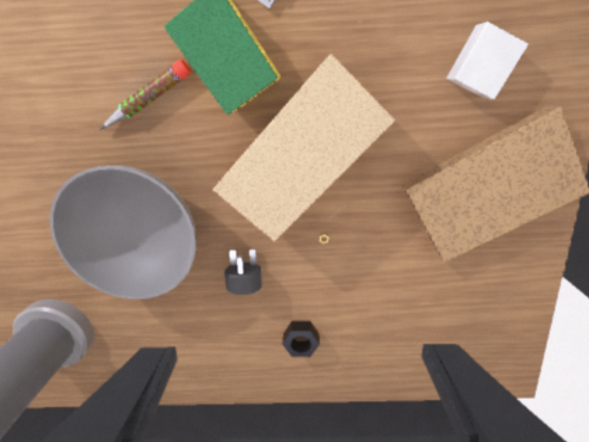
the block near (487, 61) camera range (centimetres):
31.8
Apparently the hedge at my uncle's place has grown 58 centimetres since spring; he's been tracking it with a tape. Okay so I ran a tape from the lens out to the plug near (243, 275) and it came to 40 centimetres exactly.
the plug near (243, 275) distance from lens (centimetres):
40
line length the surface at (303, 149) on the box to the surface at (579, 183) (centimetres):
27.1
